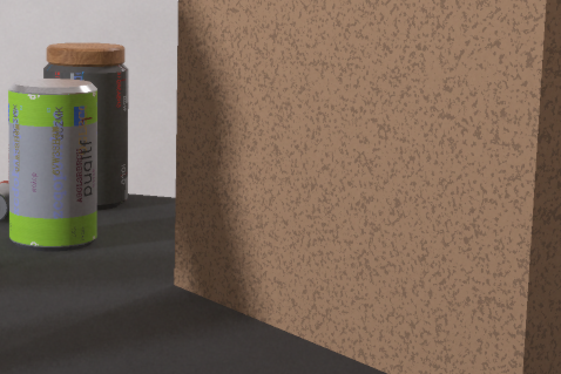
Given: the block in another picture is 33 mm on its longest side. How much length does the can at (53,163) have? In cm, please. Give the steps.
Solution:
Depth ≈ 93.3 cm
Edges: (52, 79), (52, 250)
Size in the image = 250 - 79 = 171 px
Focal length ≈ 1270 px
Physical size = depth * size in the image / focal length = 93.3 * 171 / 1270 = 12.6 cm
